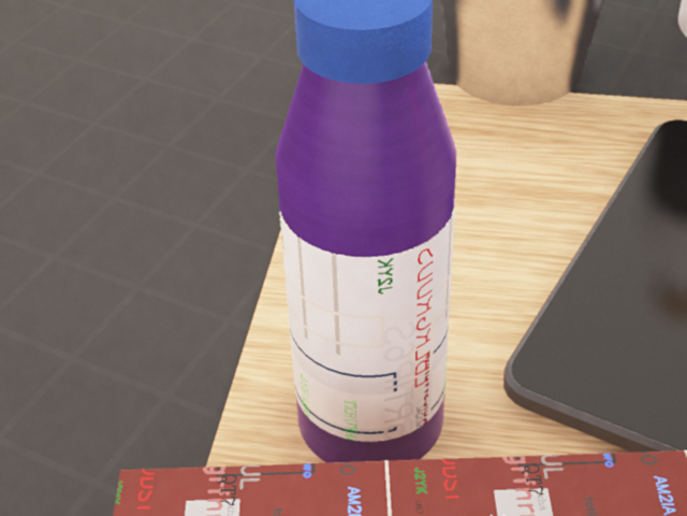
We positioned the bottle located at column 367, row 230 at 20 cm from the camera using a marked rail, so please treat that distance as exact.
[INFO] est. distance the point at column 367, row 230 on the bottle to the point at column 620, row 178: 14.9 cm
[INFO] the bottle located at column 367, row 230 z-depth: 20 cm
